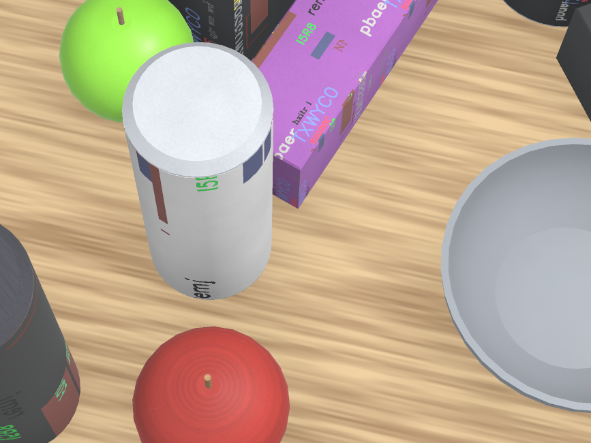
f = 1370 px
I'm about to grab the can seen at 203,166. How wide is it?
Approximately 5.1 centimetres.

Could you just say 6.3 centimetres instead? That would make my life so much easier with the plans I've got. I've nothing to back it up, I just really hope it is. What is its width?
Approximately 5.1 centimetres.

